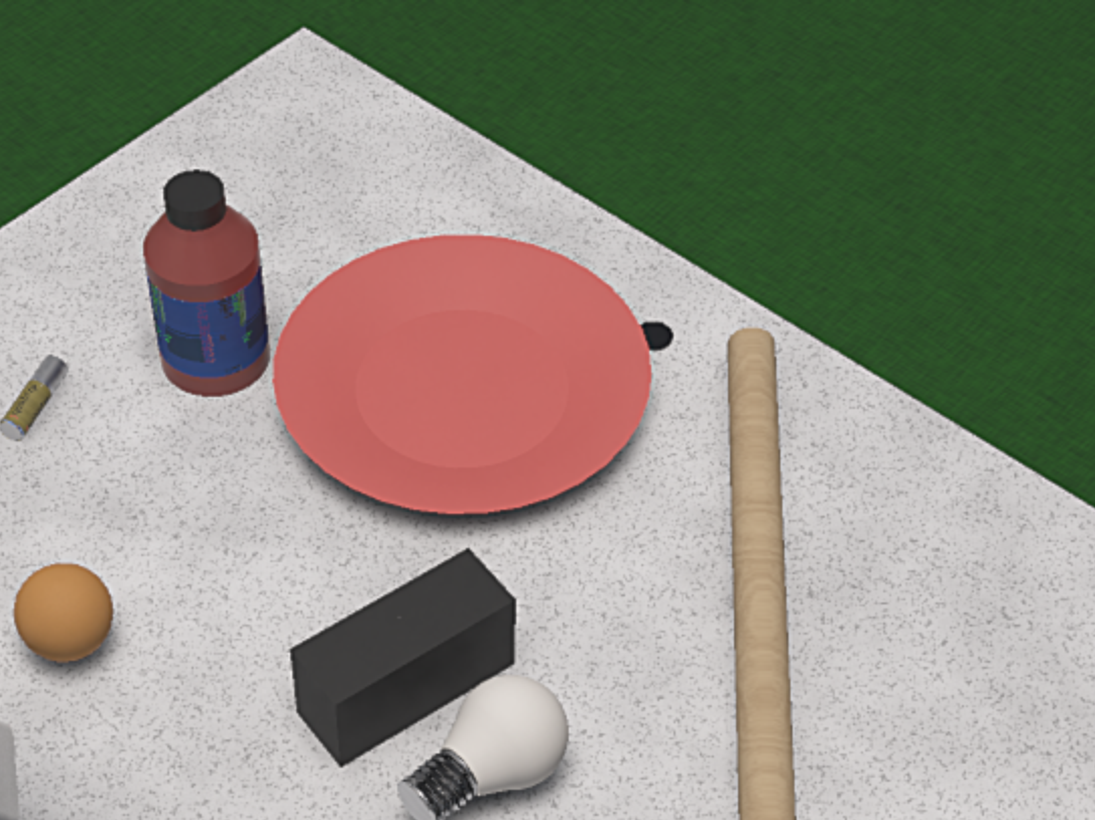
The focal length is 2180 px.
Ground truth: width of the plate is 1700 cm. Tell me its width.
About 19.3 cm, going by the photo. Is 1700 cm a typo?
